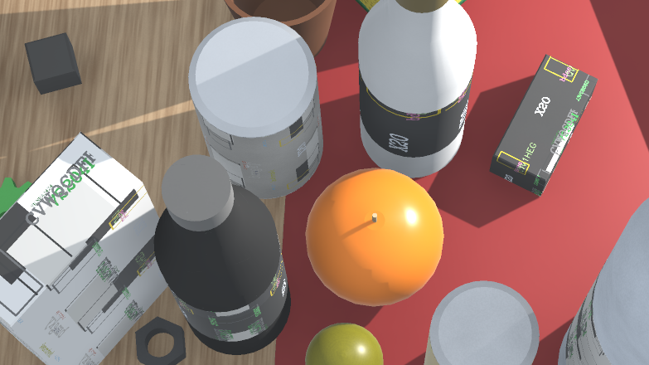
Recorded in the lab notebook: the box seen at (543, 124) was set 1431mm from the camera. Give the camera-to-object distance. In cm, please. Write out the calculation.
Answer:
Depth ≈ 143.1 cm (from the question)
Answer: 143.1 cm
